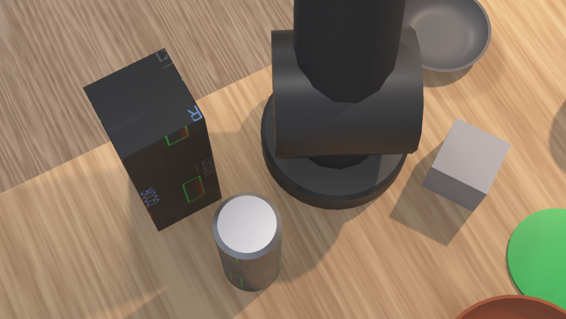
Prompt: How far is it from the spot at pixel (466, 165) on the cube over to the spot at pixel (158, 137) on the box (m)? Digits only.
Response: 0.29

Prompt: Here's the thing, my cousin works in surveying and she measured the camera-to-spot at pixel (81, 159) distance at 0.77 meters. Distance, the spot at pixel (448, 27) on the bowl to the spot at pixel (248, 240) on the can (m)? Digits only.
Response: 0.35

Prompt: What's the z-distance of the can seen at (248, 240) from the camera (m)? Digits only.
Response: 0.61

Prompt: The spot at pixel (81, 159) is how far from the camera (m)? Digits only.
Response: 0.77

